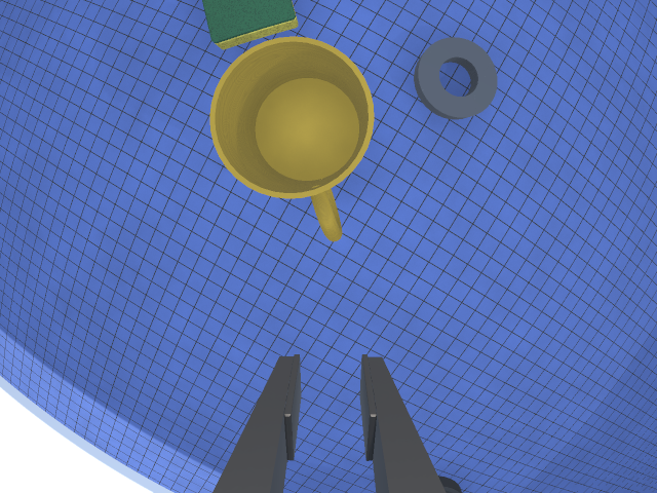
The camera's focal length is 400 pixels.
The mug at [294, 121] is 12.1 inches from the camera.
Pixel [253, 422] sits 2.9 inches from the camera.
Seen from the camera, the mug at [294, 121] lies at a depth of 12.1 inches.
